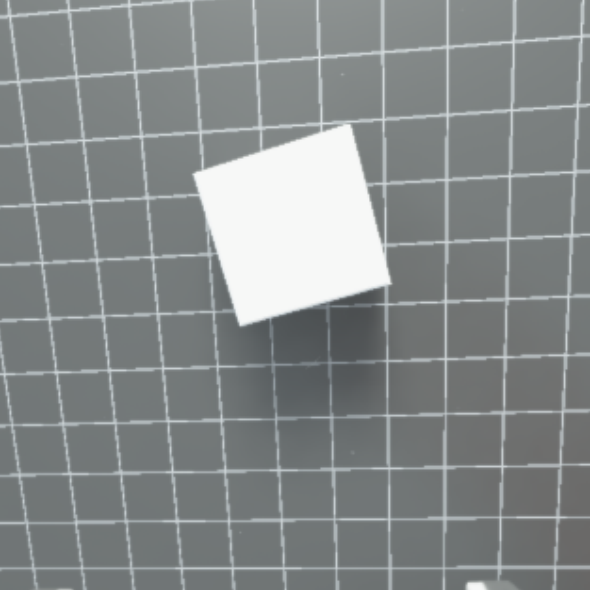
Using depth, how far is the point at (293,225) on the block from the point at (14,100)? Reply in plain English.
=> They're about 13.6 cm apart.
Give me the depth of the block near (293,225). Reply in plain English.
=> Approximately 24.7 cm.
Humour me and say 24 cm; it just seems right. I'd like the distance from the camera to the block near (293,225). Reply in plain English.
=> Depth: 24.7 cm.
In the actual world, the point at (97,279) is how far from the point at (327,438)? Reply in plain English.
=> The distance is about 12 cm.
